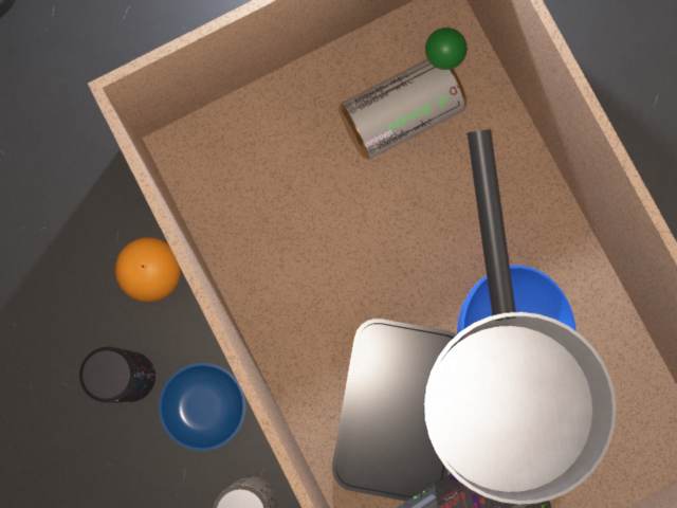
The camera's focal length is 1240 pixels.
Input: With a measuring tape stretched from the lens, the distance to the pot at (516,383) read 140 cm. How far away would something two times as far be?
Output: 280 cm
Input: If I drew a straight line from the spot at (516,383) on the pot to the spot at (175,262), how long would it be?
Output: About 42.9 cm
